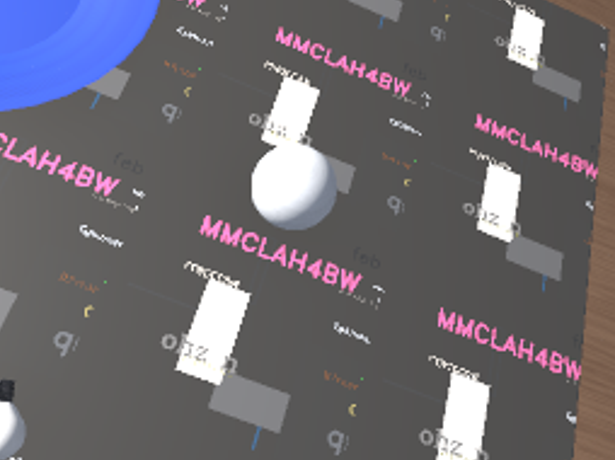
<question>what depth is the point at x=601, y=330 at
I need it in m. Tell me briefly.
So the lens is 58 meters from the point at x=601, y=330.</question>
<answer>58 meters can't be right. It looks like about 1.526 meters.</answer>
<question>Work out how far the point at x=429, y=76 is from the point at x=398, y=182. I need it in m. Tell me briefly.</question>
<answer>It comes to 0.108 meters.</answer>
